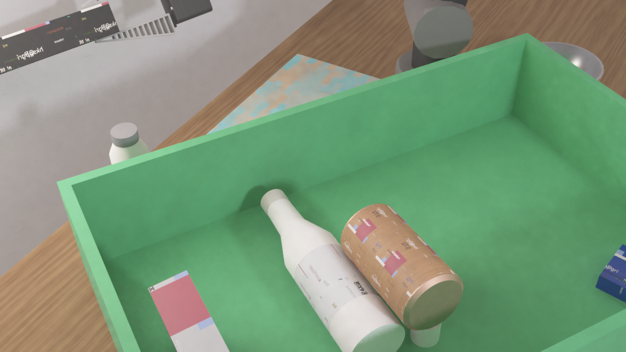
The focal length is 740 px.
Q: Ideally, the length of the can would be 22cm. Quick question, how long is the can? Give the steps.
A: Depth ~ 71.1 cm
Edge pixels: (356, 212), (446, 318)
Apparent span = sqrt((446 - 356)**2 + (318 - 212)**2) = 139 px
Physical span = depth * apparent span / focal length = 71.1 * 139 / 740 = 13.4 cm
